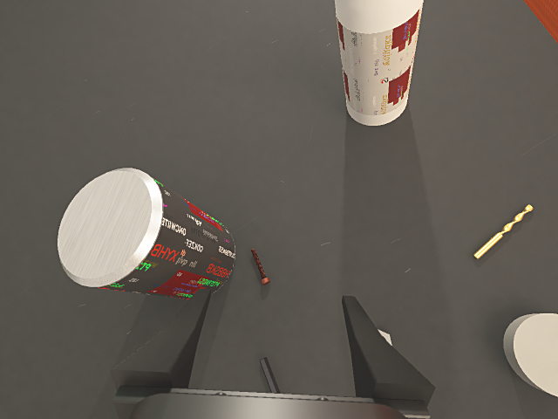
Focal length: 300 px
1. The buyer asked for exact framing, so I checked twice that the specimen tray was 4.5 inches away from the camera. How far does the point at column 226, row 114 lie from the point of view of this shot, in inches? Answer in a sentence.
The distance from the camera to the point at column 226, row 114 is 12.8 inches.
